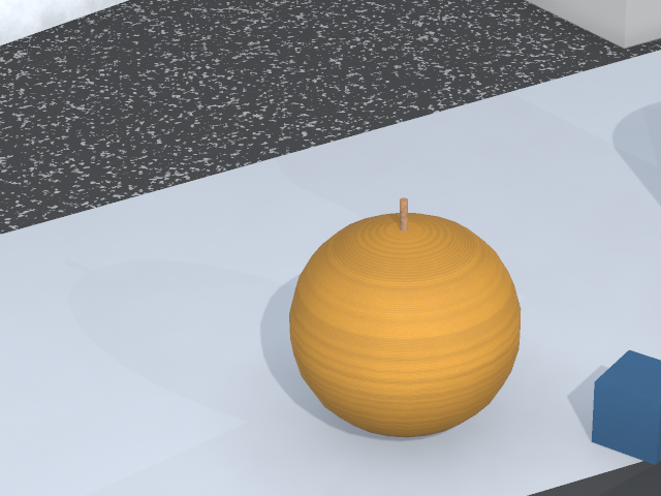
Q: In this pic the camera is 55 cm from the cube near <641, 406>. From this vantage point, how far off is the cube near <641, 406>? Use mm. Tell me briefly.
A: Seen from the camera, the cube near <641, 406> lies at a depth of 550 millimeters.
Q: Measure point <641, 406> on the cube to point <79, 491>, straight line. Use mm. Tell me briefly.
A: A string stretched from point <641, 406> on the cube to point <79, 491> would measure 174 millimeters.
